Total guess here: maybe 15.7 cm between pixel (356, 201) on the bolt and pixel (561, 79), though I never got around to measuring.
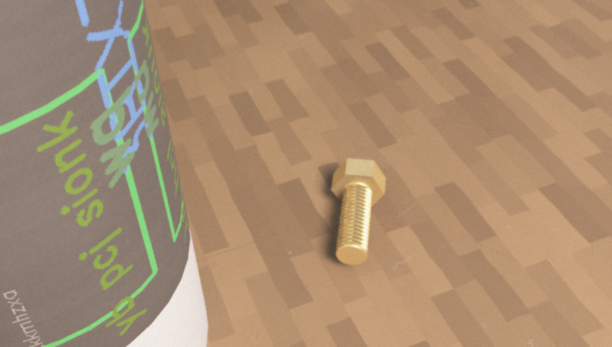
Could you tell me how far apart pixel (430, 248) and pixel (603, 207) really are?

Approximately 6.4 cm.

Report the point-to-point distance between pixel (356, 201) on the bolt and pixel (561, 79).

Approximately 12 cm.

